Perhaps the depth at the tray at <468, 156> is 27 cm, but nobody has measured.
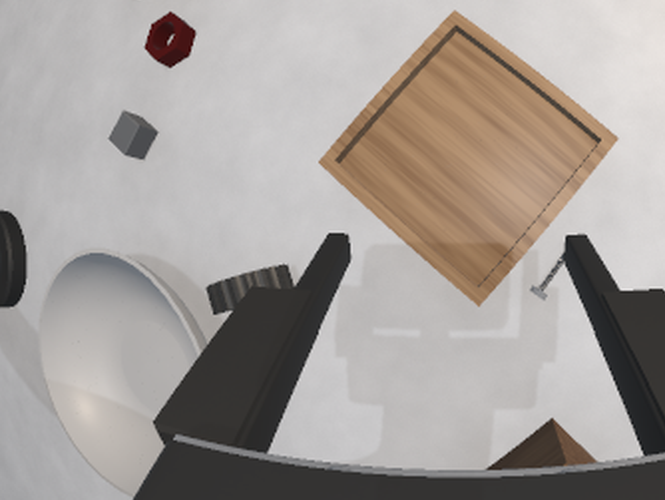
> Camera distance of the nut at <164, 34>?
29.4 cm
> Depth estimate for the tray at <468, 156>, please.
22.9 cm
